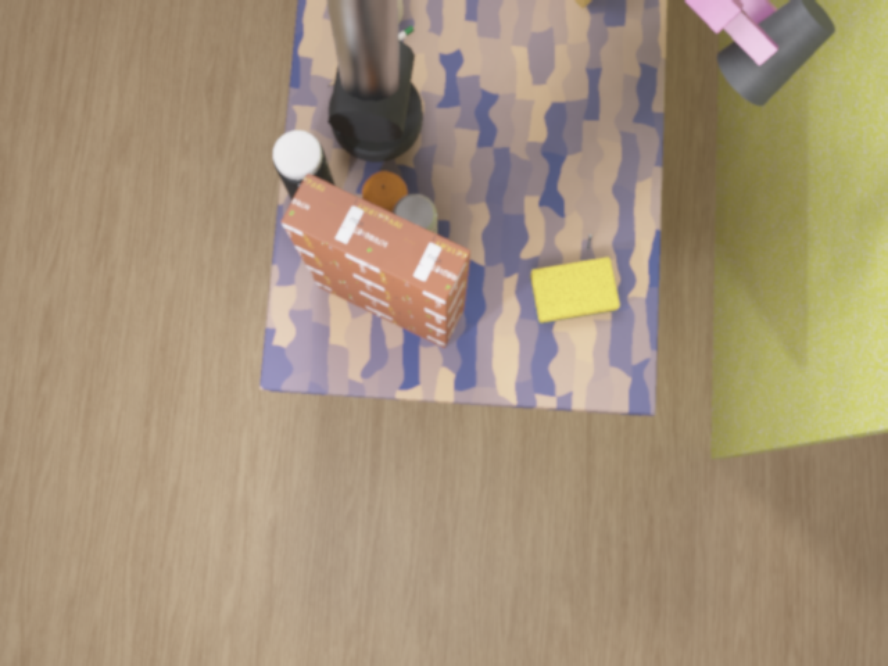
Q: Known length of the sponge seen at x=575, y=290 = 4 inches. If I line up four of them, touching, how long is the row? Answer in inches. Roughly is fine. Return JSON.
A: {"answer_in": 16}
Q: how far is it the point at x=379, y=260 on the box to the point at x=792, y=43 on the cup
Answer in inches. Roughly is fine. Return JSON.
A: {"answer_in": 17}
